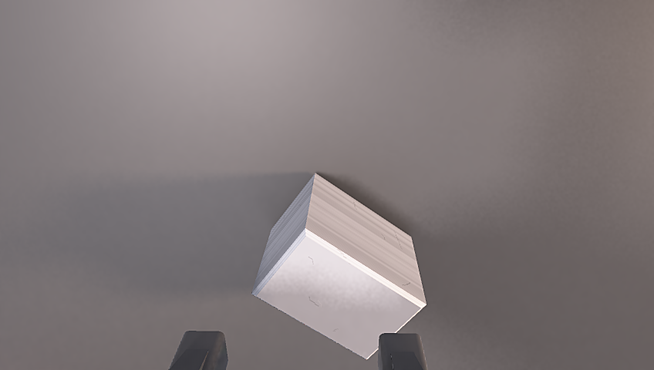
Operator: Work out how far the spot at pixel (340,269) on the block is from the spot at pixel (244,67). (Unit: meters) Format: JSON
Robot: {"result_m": 0.075}
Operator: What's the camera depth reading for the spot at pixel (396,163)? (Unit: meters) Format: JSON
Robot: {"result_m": 0.161}
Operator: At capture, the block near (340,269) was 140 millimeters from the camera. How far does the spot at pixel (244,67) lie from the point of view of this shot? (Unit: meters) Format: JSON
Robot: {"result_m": 0.158}
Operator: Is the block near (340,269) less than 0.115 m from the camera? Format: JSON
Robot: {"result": false}
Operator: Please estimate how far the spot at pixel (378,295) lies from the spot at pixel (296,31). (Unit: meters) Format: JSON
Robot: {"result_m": 0.094}
